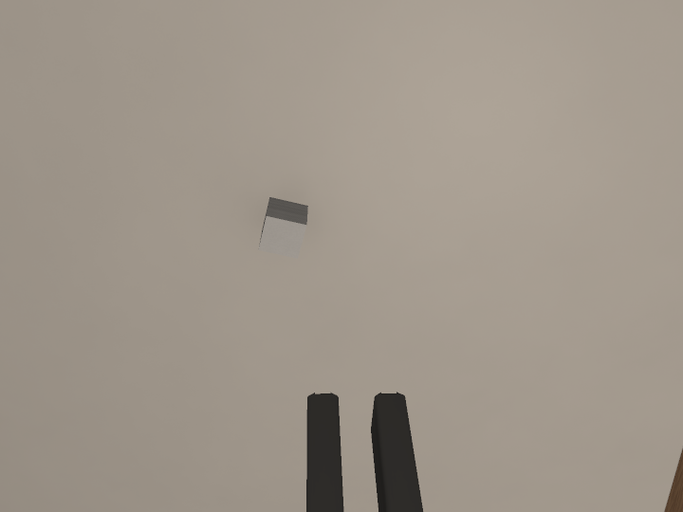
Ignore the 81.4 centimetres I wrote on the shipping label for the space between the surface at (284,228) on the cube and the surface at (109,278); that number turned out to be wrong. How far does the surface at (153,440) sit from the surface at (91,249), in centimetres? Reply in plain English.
The distance is about 15.7 centimetres.
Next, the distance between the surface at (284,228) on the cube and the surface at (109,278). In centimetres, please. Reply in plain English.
Around 11.5 centimetres, point to point.
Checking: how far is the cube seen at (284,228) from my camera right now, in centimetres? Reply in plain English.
Roughly 31.2 centimetres from the viewpoint.
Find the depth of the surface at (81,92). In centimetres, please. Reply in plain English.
About 29.4 centimetres.
